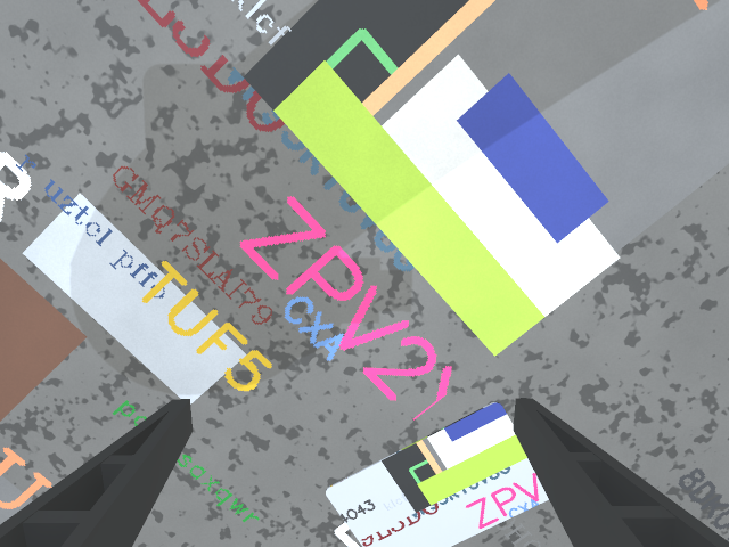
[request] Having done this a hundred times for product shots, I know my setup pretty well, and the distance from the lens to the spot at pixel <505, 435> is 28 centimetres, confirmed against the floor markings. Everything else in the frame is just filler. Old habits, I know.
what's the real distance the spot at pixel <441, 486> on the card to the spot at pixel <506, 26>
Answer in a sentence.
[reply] The distance from the spot at pixel <441, 486> on the card to the spot at pixel <506, 26> is 25 centimetres.
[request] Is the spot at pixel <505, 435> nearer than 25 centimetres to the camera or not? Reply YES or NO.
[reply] NO
